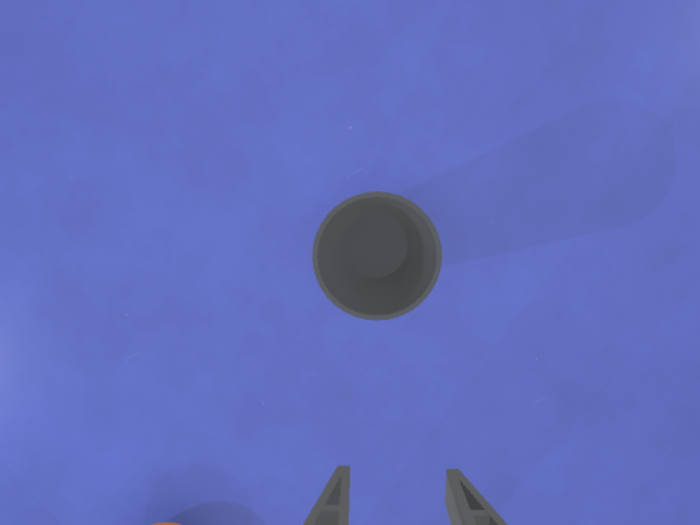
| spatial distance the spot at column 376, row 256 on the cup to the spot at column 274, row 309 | 8.4 cm |
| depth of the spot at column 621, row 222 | 39 cm |
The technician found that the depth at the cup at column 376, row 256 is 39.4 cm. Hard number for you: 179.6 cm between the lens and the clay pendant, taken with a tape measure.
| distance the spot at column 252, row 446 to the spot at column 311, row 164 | 21.3 cm |
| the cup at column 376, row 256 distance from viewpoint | 39.4 cm |
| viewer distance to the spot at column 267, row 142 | 39.1 cm |
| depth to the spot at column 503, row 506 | 41.7 cm |
